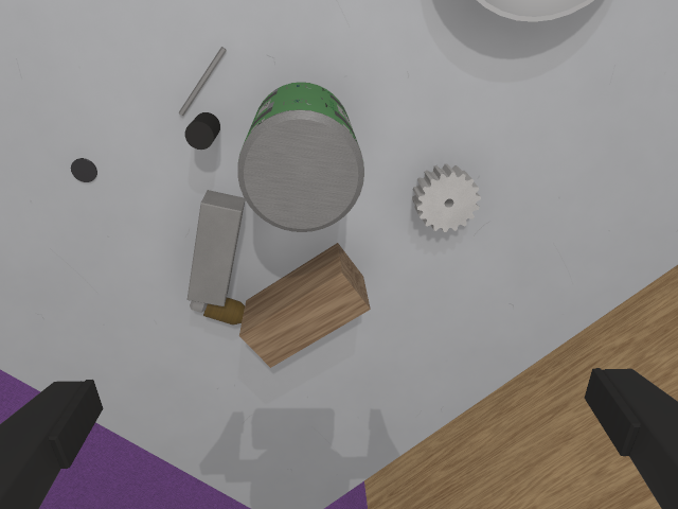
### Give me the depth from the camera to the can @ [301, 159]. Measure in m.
0.276 m.

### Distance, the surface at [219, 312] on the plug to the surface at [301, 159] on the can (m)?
0.2 m.

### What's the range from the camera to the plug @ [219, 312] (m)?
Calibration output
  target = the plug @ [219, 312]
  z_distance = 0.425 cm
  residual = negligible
Roughly 0.425 m. The 0.425 cm figure must have the wrong number or unit.

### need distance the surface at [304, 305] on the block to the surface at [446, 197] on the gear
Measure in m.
0.142 m.

